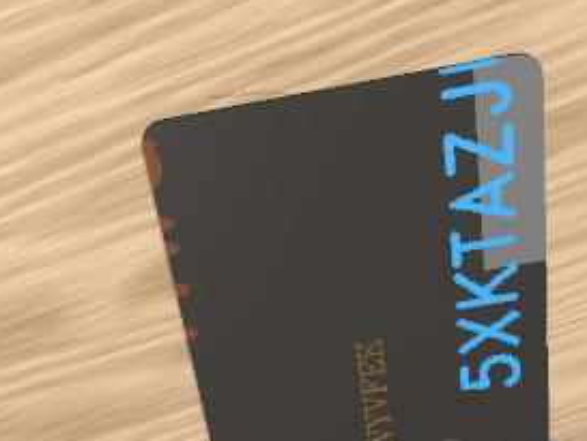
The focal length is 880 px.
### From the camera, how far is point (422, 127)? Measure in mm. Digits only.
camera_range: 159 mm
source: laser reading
159

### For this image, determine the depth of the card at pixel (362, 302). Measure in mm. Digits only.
175

